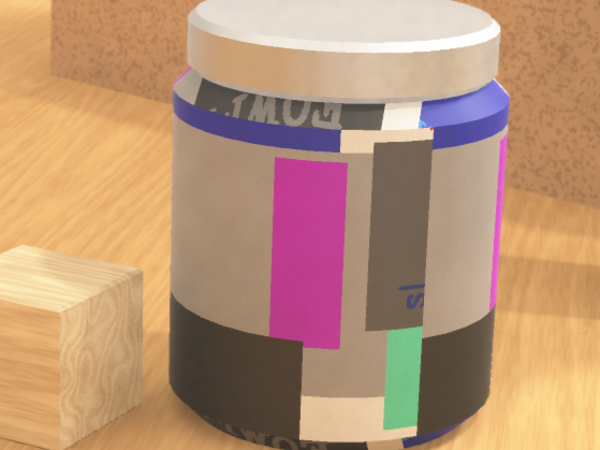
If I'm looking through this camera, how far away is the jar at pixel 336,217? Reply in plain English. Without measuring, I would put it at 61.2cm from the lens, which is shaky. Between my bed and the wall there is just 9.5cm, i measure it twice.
46.1cm.
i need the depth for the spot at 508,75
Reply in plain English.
I'd say 72.6cm.
